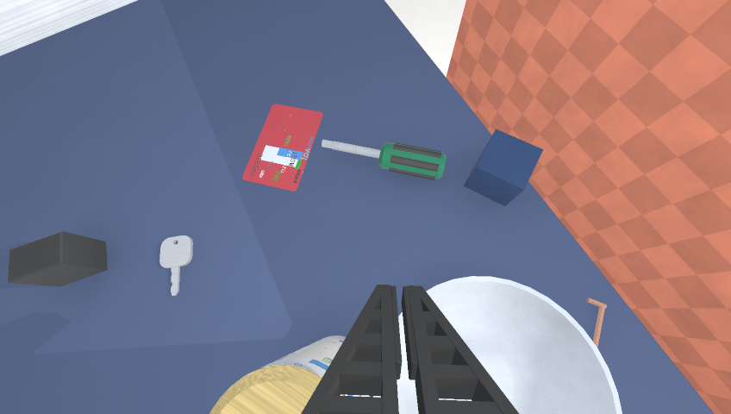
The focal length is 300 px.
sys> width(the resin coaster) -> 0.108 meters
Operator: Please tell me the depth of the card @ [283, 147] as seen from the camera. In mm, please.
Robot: 283
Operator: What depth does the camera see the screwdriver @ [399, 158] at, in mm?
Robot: 246
